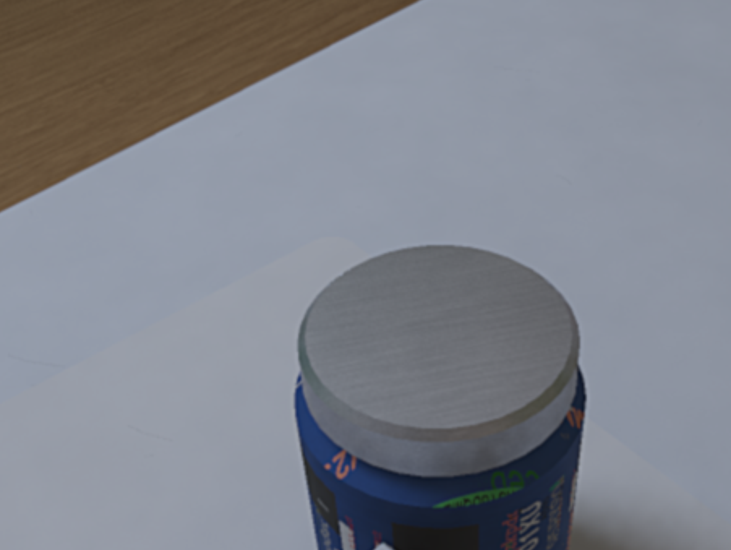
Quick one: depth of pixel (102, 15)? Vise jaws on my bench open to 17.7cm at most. 203.9cm
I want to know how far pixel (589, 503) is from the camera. 30.6cm
